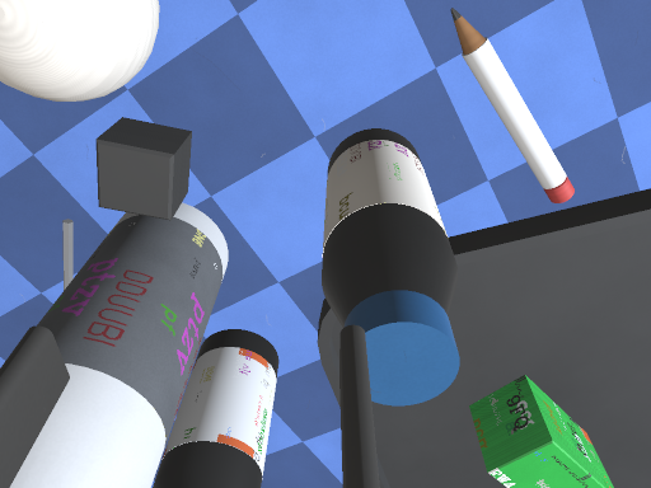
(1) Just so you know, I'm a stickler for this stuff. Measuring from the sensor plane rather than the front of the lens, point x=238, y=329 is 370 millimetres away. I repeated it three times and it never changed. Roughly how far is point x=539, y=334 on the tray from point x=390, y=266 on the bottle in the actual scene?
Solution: 229 millimetres
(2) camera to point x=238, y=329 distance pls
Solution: 370 millimetres
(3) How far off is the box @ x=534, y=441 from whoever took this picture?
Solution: 339 millimetres
